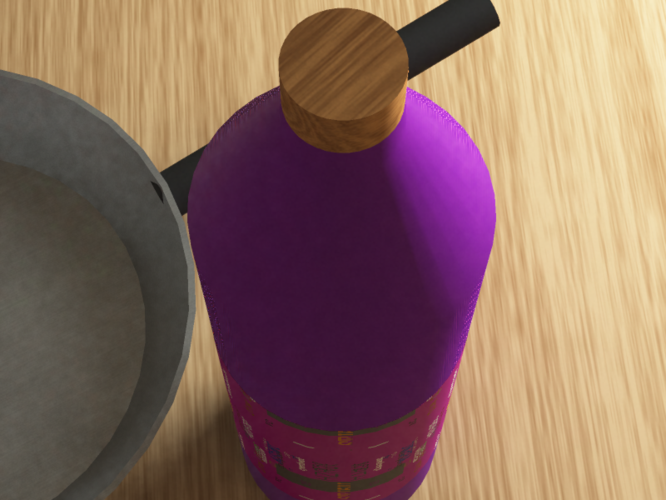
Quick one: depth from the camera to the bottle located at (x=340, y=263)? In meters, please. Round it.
Looks like 0.34 m.

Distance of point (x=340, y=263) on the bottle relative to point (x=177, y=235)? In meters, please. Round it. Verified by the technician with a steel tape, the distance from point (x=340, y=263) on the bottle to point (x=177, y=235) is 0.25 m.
You said it's 0.25 m.

